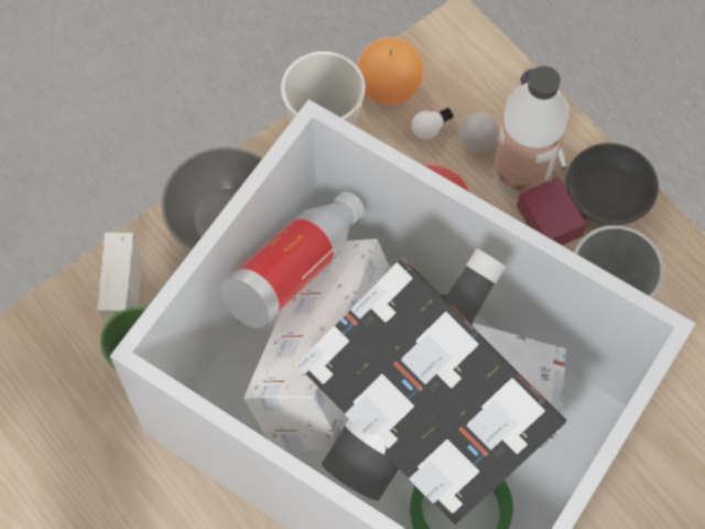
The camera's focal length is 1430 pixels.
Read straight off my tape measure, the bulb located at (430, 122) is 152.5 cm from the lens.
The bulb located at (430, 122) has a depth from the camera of 152.5 cm.
